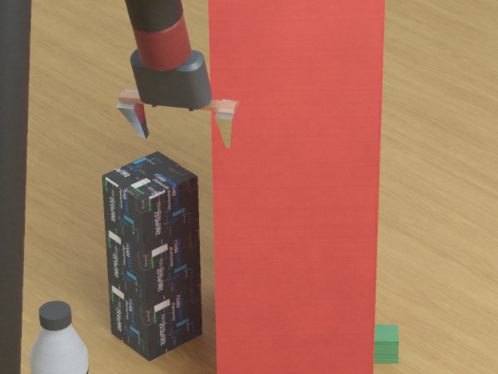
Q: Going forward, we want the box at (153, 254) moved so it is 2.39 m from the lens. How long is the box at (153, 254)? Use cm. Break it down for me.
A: Depth ≈ 191.0 cm
Opposite edges: (148, 154), (160, 355)
Apparent size = √((160 - 148)² + (355 - 154)²) = 201 px
Focal length ≈ 1840 px
Physical size = depth · apparent size / focal length = 191.0 · 201 / 1840 = 20.9 cm
